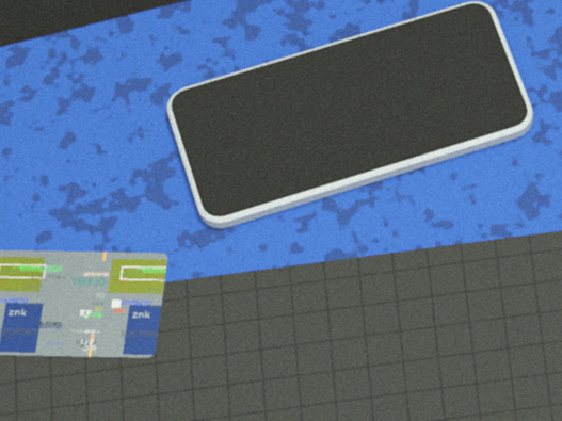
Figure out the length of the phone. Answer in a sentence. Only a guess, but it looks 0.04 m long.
The span of the phone along its longest direction is 0.16 m.
